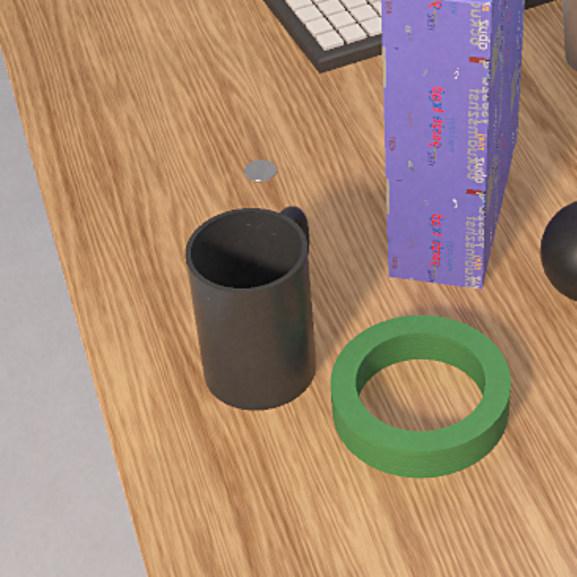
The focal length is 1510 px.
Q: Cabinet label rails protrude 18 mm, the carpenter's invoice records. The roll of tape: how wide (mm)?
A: 103
